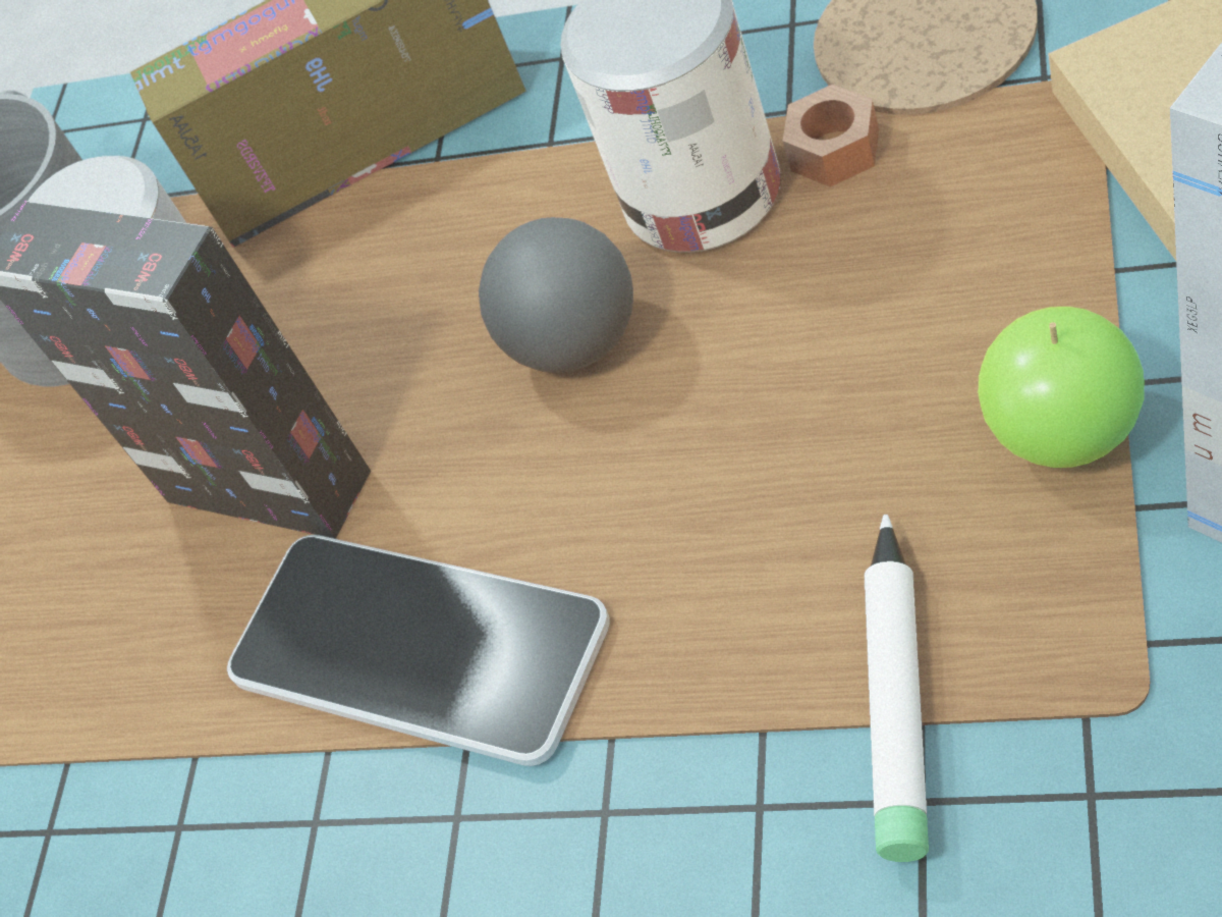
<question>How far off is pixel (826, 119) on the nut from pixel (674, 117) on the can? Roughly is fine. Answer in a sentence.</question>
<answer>Taking depth into account, pixel (674, 117) on the can and pixel (826, 119) on the nut are 11 cm apart.</answer>
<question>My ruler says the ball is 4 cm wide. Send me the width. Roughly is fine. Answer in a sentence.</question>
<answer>The true width of the ball is 4 cm.</answer>
